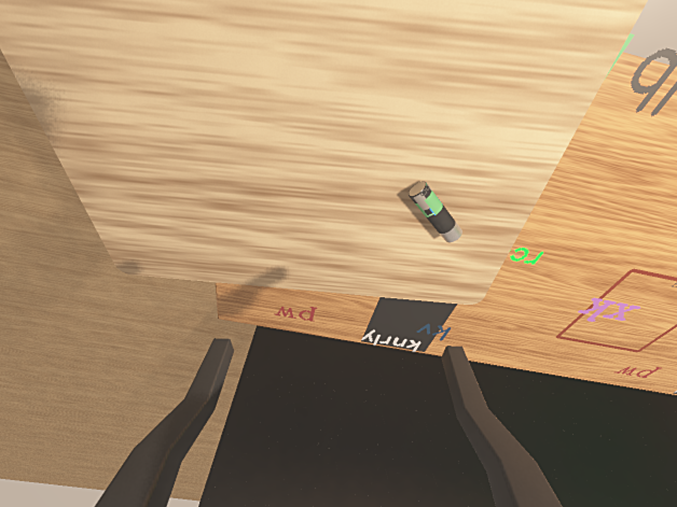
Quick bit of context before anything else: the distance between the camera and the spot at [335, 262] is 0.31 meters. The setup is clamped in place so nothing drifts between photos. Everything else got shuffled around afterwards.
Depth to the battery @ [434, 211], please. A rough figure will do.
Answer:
Depth: 0.25 meters.
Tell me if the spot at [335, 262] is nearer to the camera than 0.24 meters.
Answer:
Nope
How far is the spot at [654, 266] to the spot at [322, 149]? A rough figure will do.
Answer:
I get 0.34 meters.
